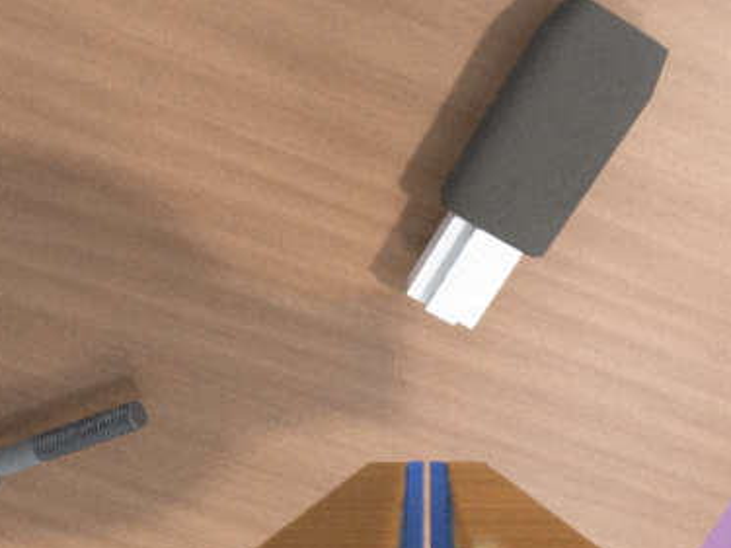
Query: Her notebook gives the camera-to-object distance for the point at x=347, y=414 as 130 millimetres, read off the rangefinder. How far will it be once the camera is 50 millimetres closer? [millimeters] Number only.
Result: 80
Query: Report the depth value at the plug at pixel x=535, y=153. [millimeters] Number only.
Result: 98
